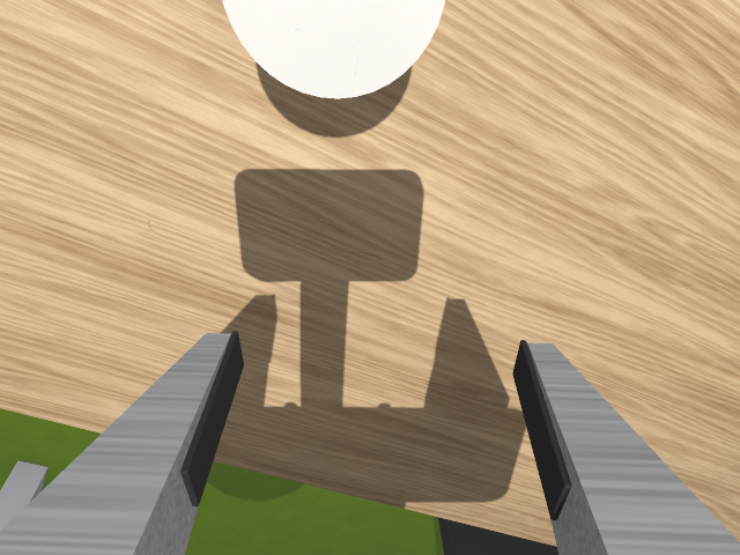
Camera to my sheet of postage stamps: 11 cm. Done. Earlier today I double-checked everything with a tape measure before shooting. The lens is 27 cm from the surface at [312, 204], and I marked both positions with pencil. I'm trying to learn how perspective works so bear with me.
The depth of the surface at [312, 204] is 27 cm.
